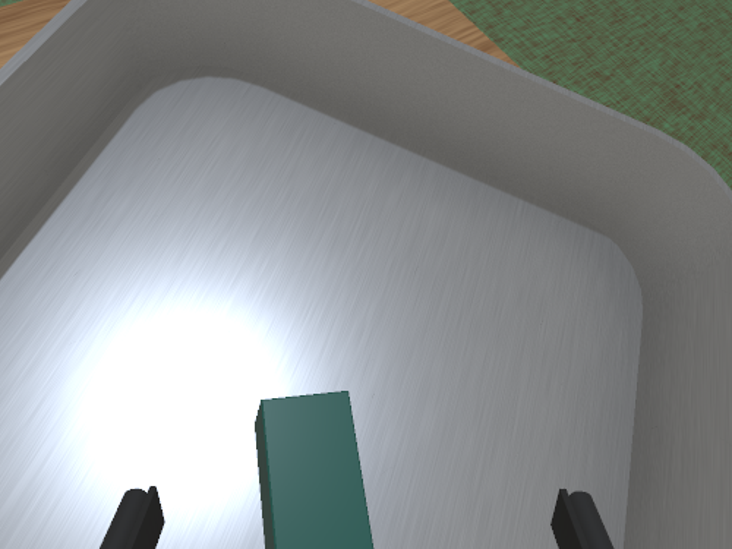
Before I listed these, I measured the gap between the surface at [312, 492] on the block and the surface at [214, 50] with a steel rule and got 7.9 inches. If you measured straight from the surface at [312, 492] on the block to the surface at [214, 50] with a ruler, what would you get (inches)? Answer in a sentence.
A string stretched from the surface at [312, 492] on the block to the surface at [214, 50] would measure 7.9 inches.

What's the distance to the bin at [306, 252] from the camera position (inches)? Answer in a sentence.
The distance between the lens and the bin at [306, 252] is 9.2 inches.

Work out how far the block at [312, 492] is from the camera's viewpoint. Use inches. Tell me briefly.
The block at [312, 492] sits 6.3 inches from the camera.

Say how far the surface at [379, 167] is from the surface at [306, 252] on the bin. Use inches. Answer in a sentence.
The direct distance between the surface at [306, 252] on the bin and the surface at [379, 167] works out to 2.3 inches.

